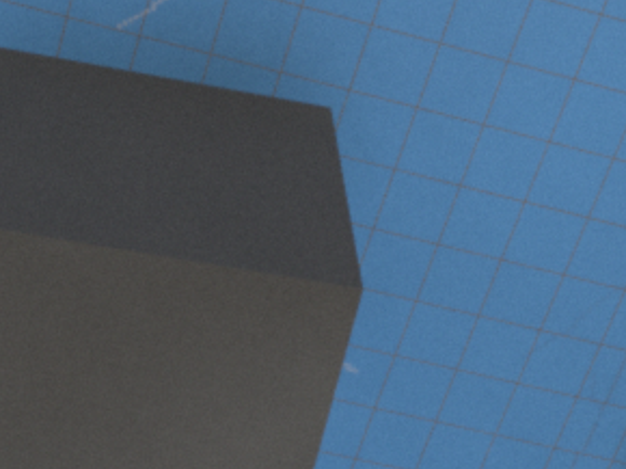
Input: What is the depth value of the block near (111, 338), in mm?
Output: I'd say 137 millimetres.
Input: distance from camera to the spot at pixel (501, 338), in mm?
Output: Maybe 192 millimetres.
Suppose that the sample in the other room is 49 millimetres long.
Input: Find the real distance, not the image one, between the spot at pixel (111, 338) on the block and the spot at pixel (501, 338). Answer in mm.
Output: I get 71 millimetres.
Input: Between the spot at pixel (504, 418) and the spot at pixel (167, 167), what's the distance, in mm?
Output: Around 73 millimetres.
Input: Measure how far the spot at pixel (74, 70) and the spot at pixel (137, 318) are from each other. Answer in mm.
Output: 43 millimetres or so.
